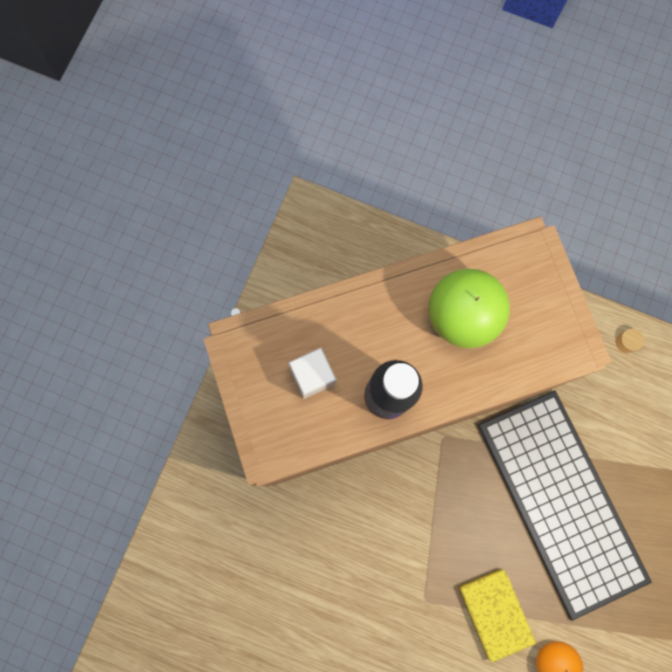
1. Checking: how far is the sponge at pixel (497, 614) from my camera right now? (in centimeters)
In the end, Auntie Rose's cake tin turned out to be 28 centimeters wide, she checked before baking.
111.5
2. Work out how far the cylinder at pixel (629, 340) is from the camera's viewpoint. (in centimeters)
119.5
